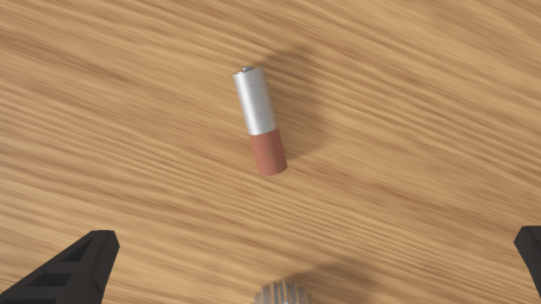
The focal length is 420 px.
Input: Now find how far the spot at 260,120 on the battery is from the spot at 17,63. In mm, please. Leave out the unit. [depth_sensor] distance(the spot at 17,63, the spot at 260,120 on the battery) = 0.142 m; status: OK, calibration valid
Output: 142
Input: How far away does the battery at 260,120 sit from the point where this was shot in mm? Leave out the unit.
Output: 234
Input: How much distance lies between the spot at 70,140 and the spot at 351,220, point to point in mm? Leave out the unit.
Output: 184
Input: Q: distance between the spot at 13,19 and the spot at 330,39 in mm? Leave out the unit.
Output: 177
